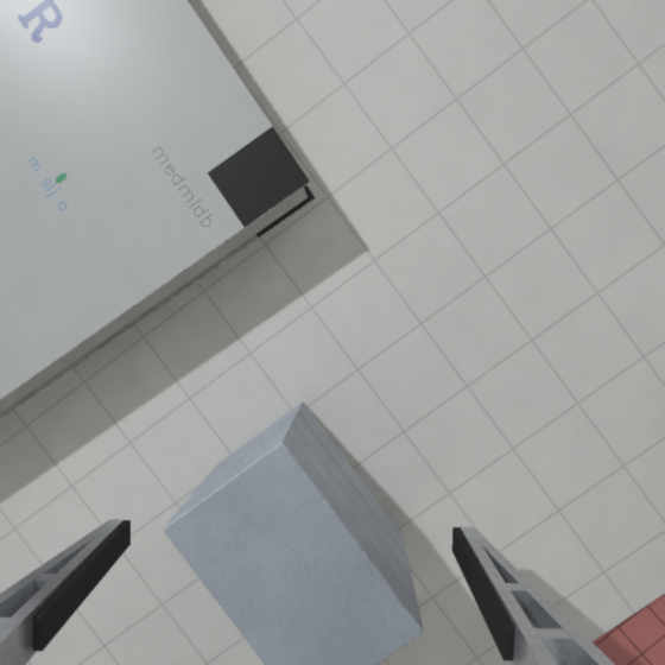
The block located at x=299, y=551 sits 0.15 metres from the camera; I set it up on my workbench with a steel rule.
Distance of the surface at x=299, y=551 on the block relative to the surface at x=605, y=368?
Approximately 0.144 metres
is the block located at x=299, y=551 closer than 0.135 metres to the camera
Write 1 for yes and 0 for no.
0
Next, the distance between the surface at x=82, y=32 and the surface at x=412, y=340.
Approximately 0.168 metres
